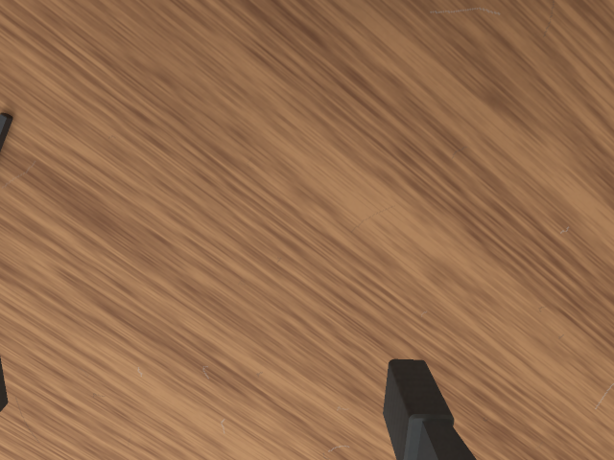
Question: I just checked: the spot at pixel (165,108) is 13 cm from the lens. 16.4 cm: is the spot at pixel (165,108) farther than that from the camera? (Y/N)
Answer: N

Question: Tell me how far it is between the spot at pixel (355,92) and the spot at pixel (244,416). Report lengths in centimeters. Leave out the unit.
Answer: 11.2

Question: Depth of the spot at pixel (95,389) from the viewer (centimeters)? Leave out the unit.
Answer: 15.6

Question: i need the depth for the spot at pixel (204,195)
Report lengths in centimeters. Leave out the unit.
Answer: 13.8

